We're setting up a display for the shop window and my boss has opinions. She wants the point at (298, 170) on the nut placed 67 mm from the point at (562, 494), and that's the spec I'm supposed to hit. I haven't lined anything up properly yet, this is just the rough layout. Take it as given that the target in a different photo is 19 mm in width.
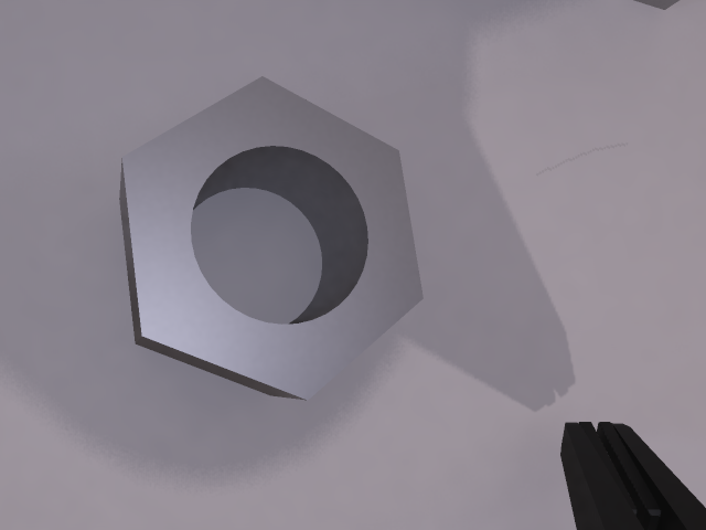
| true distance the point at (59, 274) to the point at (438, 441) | 56 mm. |
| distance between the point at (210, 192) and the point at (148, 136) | 12 mm. |
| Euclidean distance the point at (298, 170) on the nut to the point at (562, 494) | 65 mm. |
